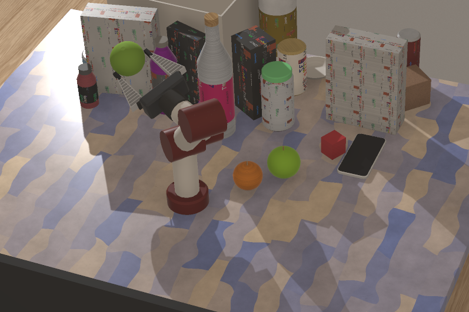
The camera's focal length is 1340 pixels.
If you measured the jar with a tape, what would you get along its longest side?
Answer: That's around 0.16 m.
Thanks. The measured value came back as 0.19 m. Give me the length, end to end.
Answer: 0.19 m, as you mentioned.
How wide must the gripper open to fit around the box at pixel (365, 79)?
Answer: 0.21 m
